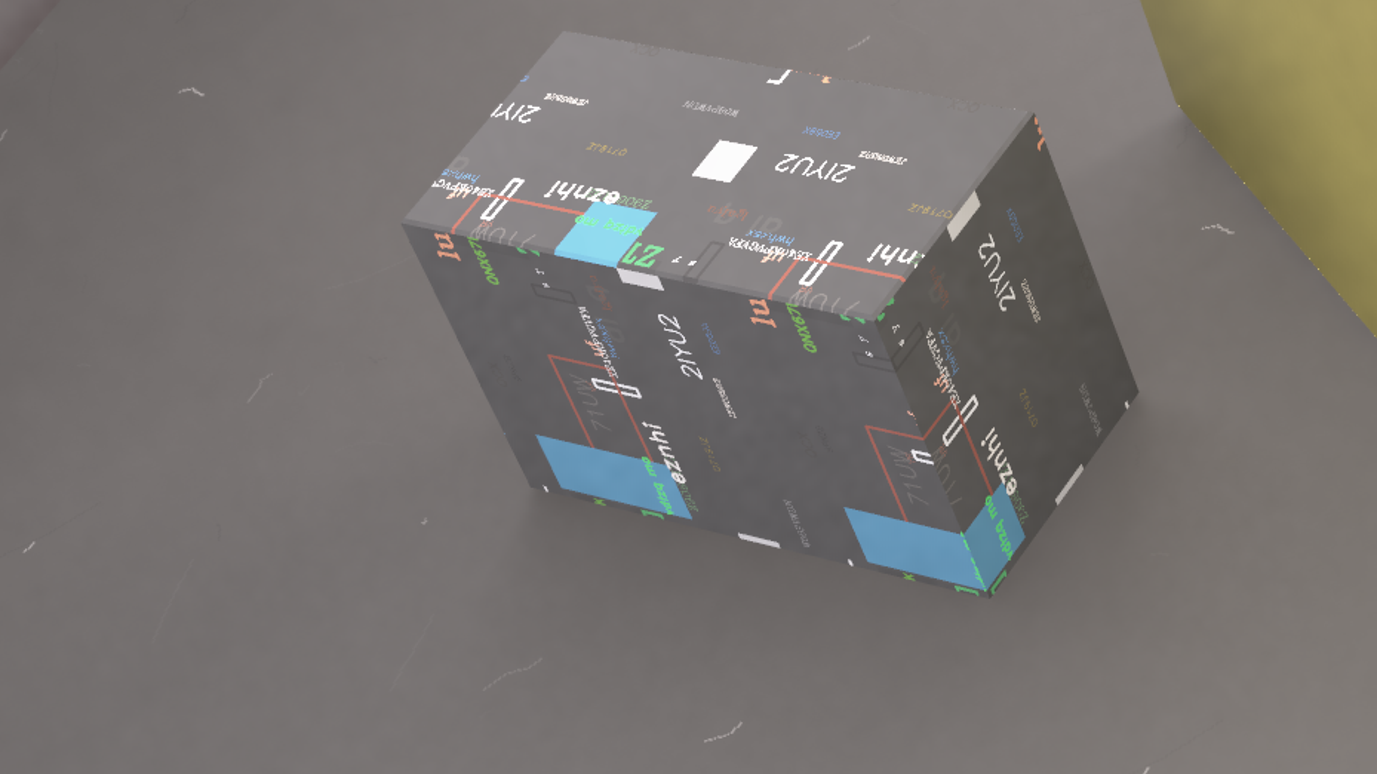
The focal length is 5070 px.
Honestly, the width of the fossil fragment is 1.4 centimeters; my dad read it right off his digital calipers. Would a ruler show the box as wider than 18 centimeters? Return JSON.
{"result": false}

